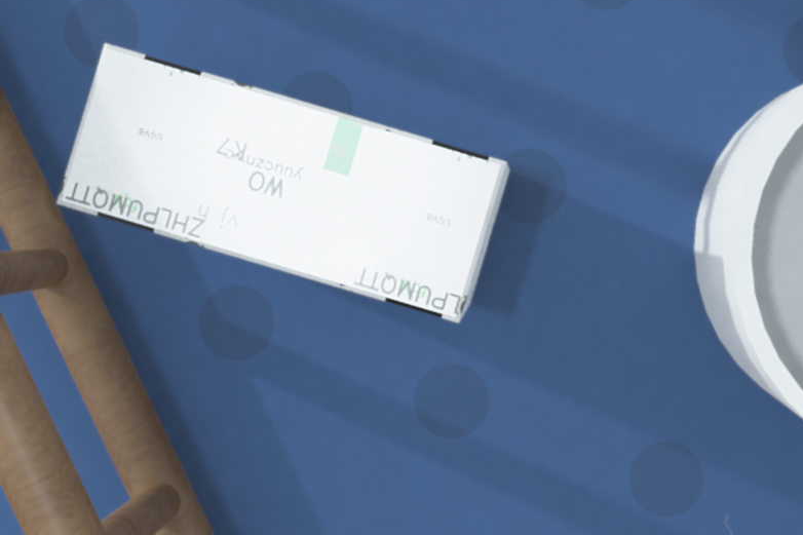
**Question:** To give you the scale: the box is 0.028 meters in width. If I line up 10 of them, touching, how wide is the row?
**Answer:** 0.28 meters

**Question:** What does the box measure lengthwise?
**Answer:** roughly 0.072 meters

